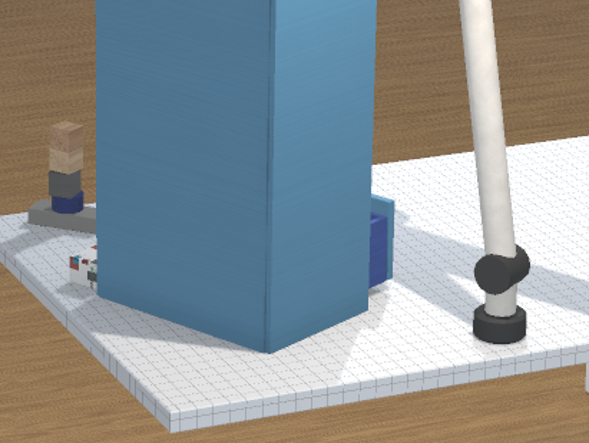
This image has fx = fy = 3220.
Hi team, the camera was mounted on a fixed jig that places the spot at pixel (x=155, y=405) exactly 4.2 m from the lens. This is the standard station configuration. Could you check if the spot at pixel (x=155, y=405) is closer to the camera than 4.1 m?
No
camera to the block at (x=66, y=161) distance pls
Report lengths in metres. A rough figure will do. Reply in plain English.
Depth: 4.7 m.
